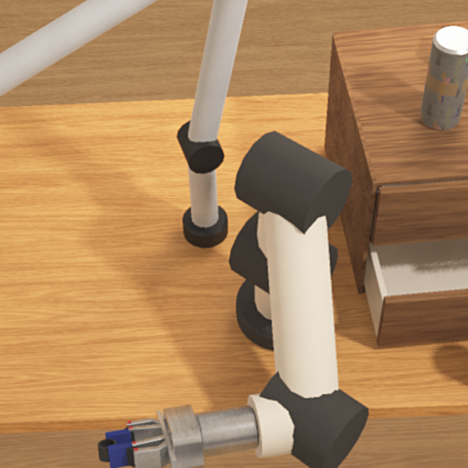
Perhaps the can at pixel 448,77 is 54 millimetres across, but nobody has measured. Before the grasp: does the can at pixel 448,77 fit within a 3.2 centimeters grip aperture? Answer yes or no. no
